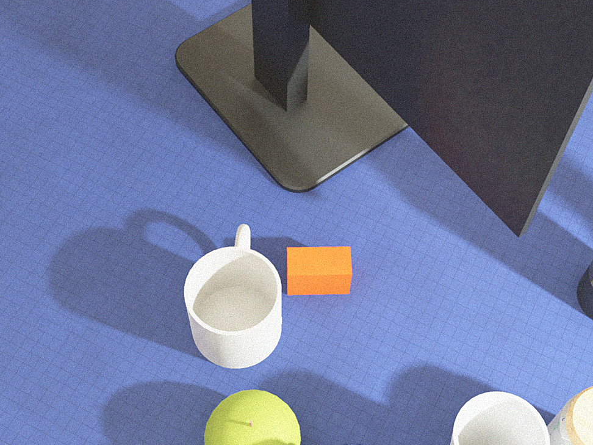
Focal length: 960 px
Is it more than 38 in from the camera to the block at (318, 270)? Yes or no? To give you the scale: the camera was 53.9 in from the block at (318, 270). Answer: Yes.
